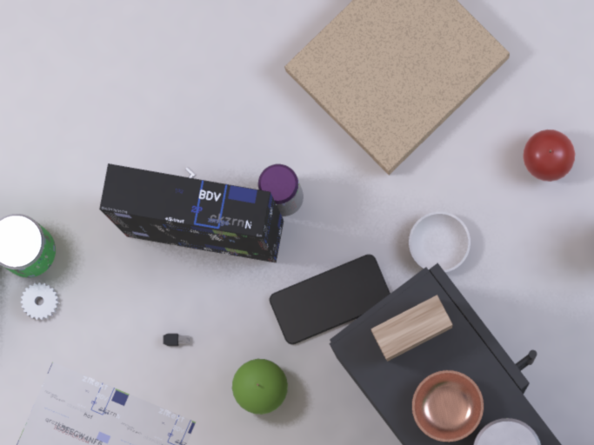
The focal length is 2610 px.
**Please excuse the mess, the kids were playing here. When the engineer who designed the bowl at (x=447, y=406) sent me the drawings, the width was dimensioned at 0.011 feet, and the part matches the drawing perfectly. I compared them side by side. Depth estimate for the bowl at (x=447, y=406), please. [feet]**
10.6 feet

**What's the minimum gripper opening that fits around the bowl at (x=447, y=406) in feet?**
About 0.3 feet, going by the photo. Is 0.011 feet a typo?

